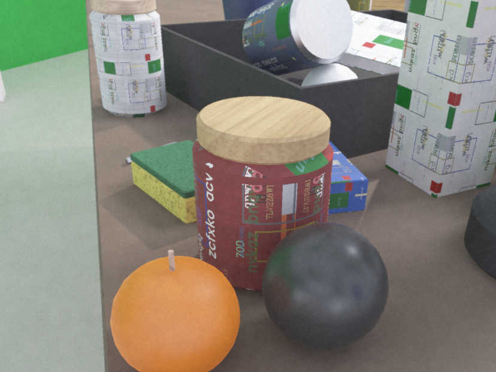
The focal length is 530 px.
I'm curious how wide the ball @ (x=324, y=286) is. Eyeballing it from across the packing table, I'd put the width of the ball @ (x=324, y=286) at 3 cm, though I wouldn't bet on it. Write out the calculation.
Depth ≈ 26.5 cm
Edges: (266, 310), (383, 261)
Span in the image = √((383 − 266)² + (310 − 261)²) = 127 px
Real span = depth × span in the image ÷ focal length = 26.5 × 127 ÷ 530 = 6.3 cm
